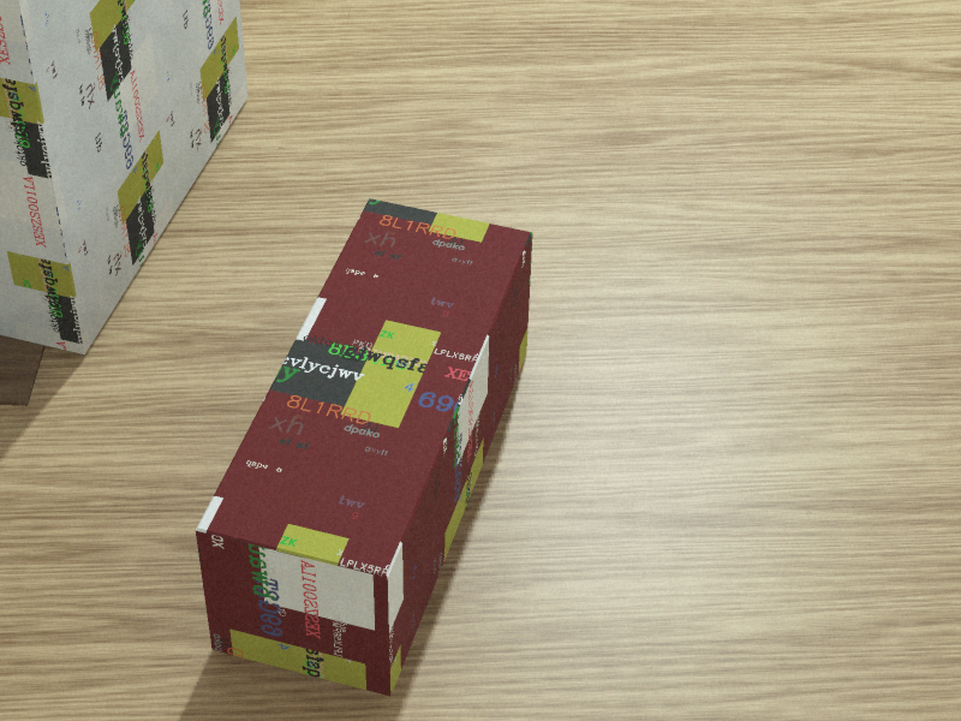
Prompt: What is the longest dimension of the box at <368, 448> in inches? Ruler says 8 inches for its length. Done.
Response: 8 inches

